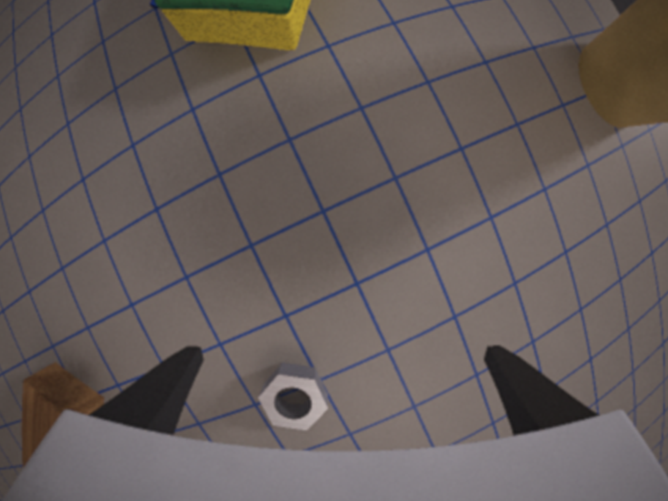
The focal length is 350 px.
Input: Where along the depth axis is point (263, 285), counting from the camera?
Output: about 0.149 meters
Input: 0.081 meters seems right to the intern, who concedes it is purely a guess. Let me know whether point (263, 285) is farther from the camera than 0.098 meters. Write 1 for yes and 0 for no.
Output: 1
